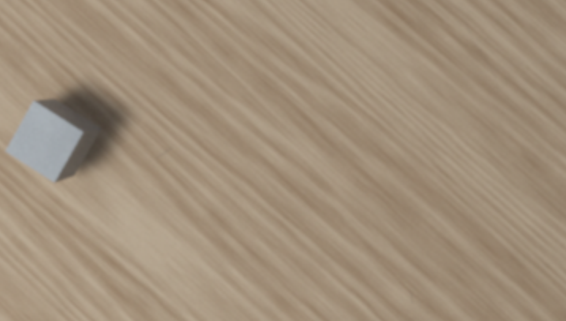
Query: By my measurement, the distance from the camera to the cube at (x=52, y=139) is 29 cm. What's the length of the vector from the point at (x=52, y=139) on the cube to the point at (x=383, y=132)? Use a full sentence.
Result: Measured point to point, the point at (x=52, y=139) on the cube and the point at (x=383, y=132) are 10.5 cm apart.
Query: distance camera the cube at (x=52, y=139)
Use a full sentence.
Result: The distance from the camera to the cube at (x=52, y=139) is 29 cm.
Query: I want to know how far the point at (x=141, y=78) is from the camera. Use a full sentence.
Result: Along the camera's viewing axis, the point at (x=141, y=78) is 30.4 cm out.
